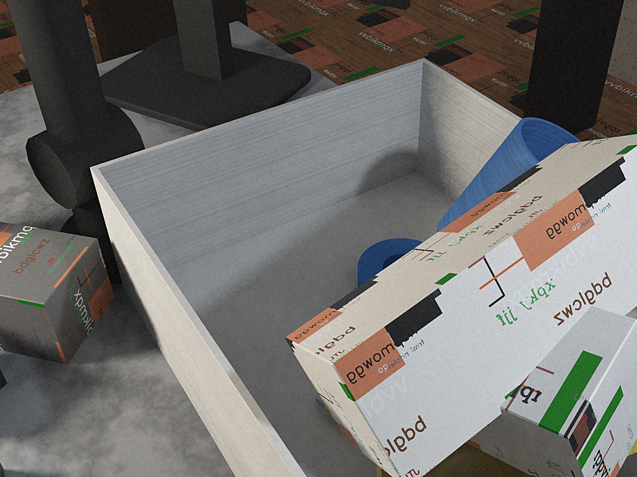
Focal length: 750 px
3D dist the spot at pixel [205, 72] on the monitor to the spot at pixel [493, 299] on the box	0.608 meters.
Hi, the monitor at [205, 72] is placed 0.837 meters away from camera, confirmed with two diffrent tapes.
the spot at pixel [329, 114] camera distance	0.604 meters.
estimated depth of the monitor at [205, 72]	0.837 meters.
